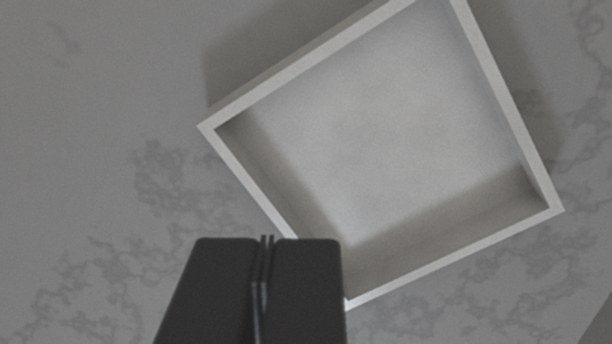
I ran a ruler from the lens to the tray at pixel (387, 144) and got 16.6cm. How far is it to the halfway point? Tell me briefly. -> It works out to 8.3cm.
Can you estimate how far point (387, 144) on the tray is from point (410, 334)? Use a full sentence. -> The straight-line distance between point (387, 144) on the tray and point (410, 334) is 9.6cm.
